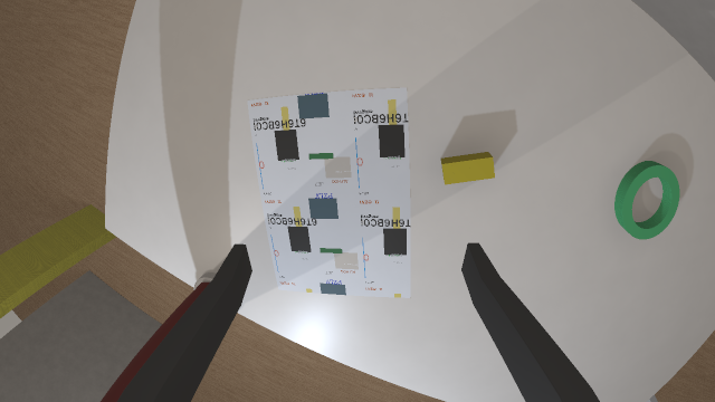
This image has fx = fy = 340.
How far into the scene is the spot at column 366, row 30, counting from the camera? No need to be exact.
37 centimeters, roughly.
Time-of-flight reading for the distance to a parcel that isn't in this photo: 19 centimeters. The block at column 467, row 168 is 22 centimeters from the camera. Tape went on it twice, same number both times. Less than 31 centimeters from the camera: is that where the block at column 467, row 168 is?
Yes.
